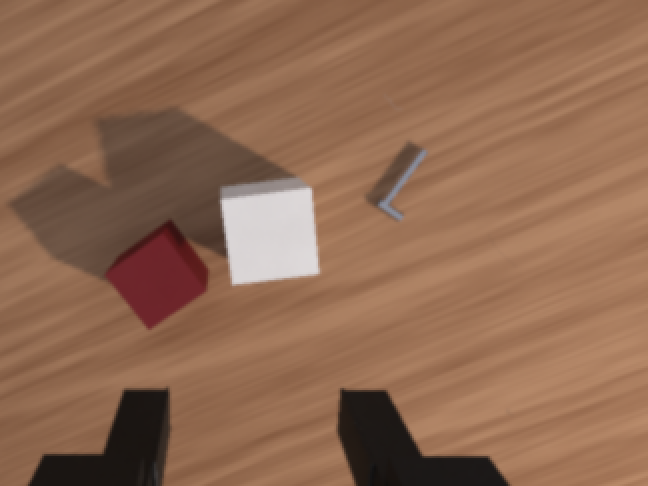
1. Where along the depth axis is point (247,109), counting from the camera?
236 millimetres
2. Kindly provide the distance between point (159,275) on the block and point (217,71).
98 millimetres
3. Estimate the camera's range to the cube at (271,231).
214 millimetres
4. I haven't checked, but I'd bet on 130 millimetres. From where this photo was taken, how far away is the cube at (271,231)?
214 millimetres
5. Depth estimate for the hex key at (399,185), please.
255 millimetres
